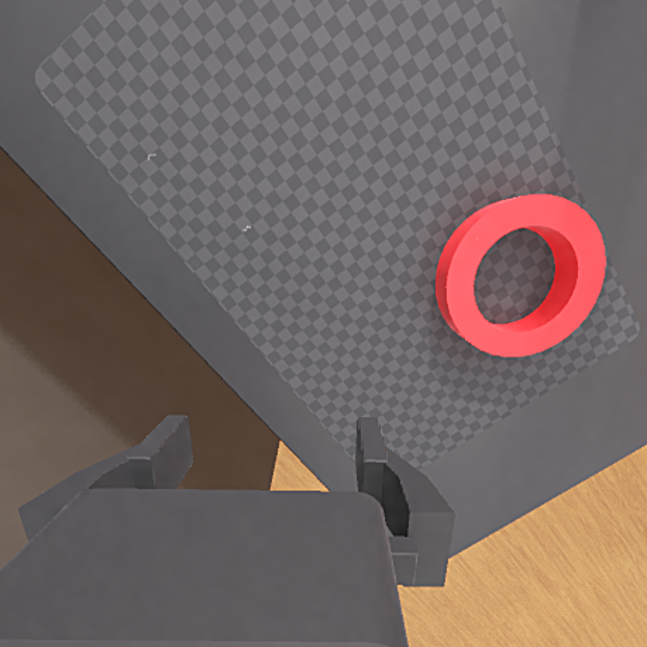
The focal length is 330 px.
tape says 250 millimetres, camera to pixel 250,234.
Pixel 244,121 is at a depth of 233 millimetres.
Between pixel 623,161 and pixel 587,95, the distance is 55 millimetres.
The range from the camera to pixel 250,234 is 250 millimetres.
